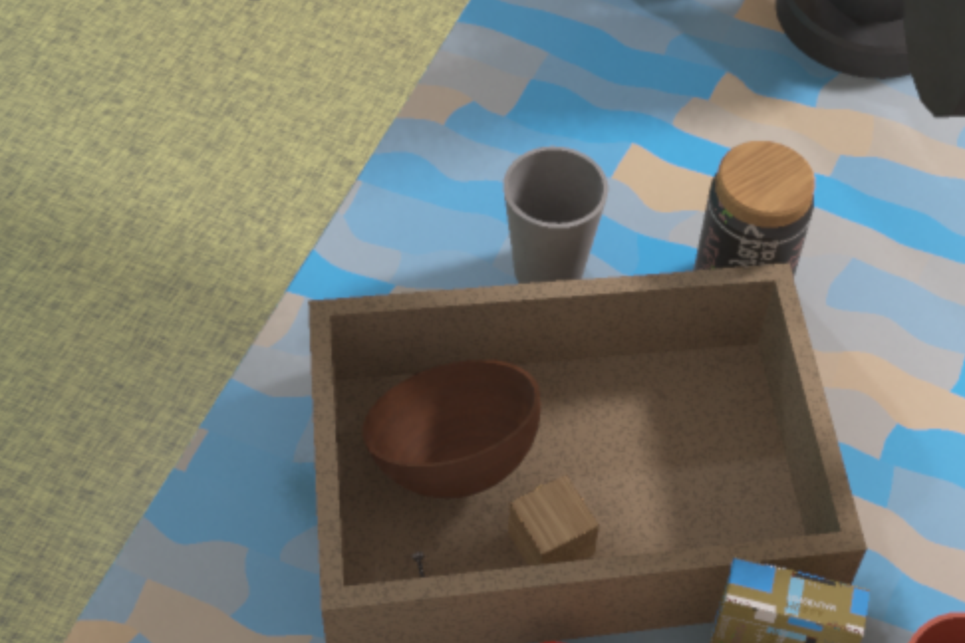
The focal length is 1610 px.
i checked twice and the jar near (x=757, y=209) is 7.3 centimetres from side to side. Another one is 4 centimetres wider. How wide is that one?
11.3 centimetres
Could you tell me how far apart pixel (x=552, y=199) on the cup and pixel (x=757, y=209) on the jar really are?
about 17.8 centimetres
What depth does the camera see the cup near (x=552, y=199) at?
about 121.7 centimetres
